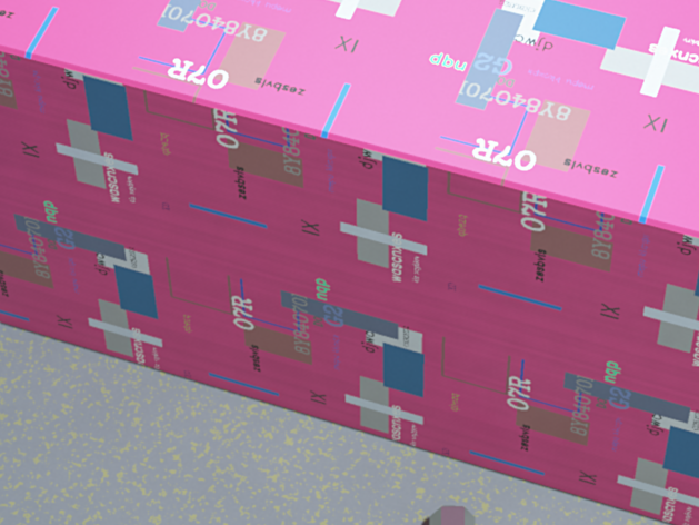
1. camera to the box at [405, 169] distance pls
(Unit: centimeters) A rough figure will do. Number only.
40
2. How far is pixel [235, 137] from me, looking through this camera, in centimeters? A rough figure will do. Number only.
41
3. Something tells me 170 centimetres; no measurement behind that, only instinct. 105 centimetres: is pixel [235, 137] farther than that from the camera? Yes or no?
No.
